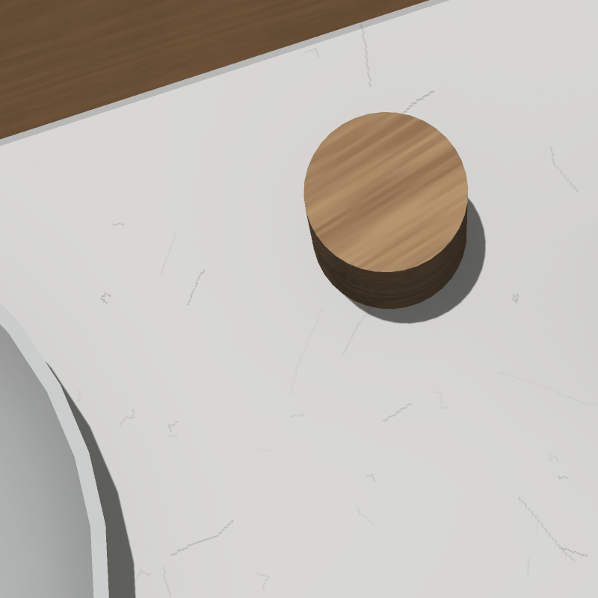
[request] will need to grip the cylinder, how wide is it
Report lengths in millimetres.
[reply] 32
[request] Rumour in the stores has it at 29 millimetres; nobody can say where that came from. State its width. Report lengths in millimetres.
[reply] 32
